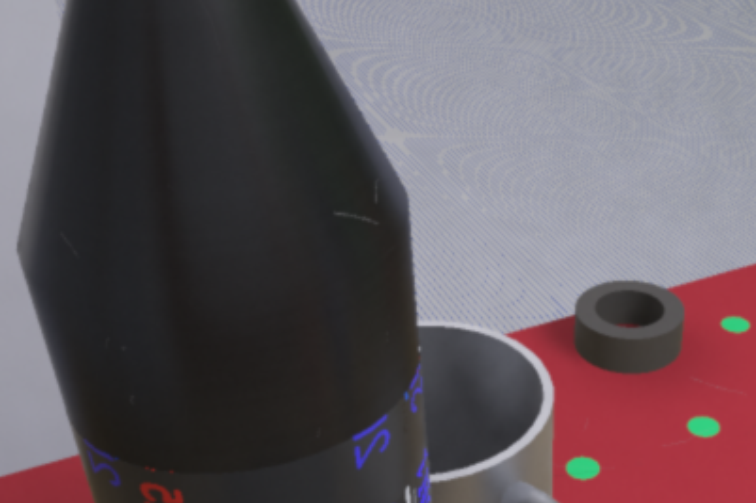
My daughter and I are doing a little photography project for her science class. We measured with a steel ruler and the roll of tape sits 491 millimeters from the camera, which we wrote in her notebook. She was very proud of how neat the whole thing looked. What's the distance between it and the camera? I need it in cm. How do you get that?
Distance ≈ 49.1 cm, as given
No estimate is needed, so the answer is 49.1 cm.
